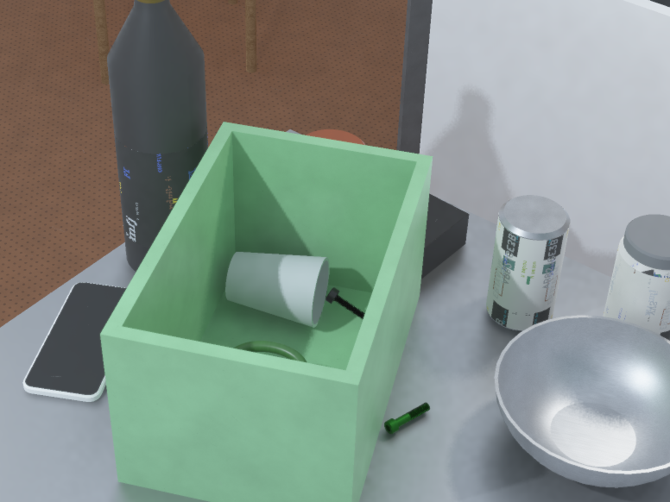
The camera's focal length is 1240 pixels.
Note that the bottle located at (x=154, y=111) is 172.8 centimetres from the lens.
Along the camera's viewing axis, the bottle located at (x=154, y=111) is 172.8 centimetres out.
